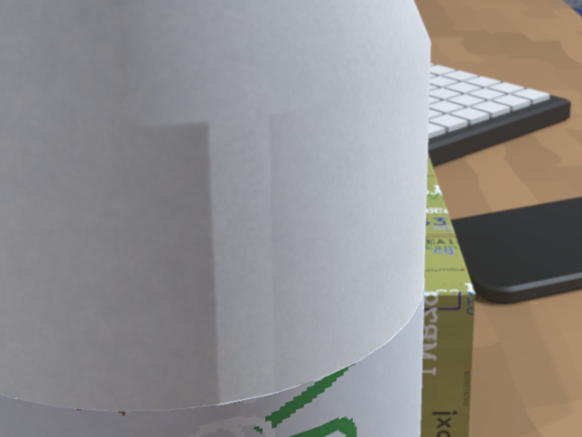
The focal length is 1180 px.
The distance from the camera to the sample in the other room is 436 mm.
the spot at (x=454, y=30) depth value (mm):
937
